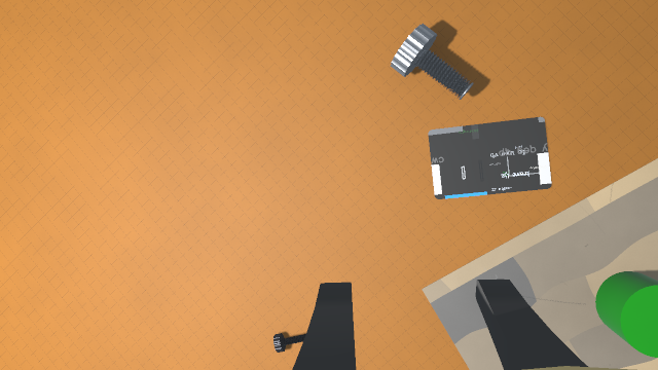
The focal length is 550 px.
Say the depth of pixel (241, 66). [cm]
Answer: 45.1 centimeters
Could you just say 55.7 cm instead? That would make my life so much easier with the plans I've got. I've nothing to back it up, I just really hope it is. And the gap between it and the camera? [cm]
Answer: 45.1 centimeters
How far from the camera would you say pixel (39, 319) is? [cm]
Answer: 48.5 centimeters
